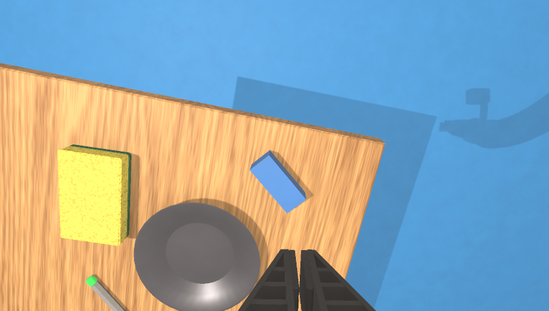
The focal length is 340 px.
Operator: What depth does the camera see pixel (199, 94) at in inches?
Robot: 50.1 in
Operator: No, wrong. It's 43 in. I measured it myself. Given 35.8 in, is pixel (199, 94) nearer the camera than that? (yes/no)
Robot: no
